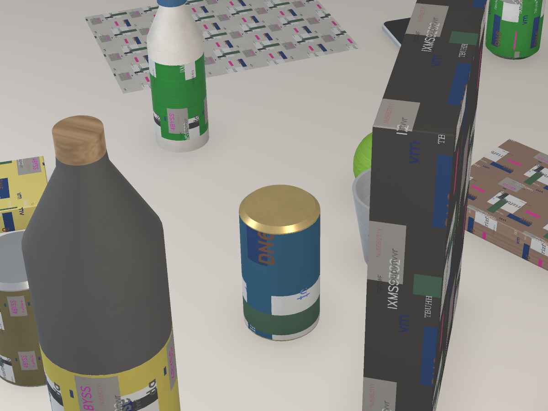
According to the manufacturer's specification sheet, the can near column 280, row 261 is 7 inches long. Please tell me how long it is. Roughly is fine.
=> 7 inches.
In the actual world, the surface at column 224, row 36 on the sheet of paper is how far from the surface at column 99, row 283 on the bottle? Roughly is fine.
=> 42 inches.
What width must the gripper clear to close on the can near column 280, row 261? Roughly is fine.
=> 3 inches.
